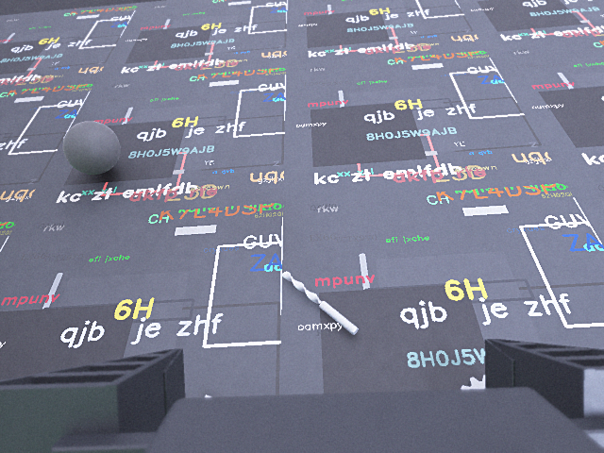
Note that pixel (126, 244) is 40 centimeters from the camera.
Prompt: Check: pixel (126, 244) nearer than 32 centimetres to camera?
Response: nope

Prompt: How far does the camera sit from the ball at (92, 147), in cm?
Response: The camera is 43.5 centimetres from the ball at (92, 147).

